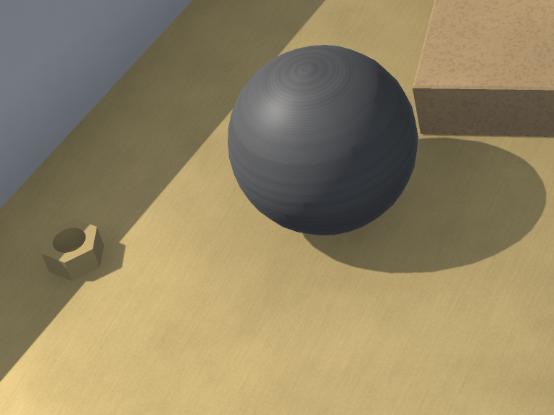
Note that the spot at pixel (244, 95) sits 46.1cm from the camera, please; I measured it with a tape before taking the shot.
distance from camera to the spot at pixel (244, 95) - 46.1cm
